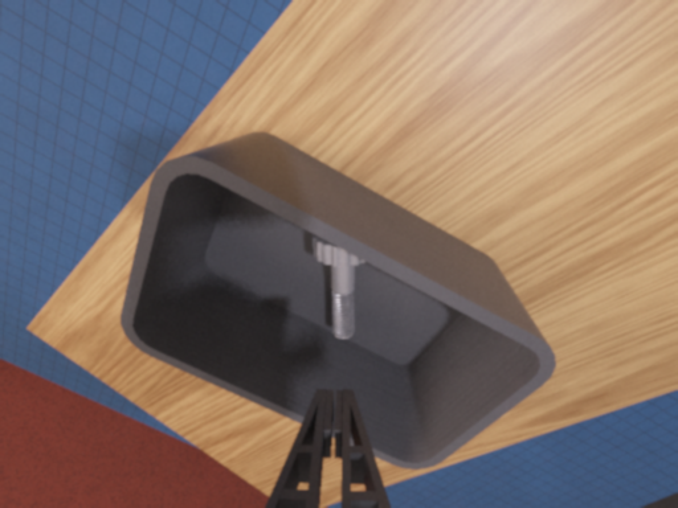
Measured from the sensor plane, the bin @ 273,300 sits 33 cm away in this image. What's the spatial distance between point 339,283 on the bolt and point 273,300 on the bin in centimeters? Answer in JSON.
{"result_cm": 9.4}
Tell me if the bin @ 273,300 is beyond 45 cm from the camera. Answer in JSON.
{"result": false}
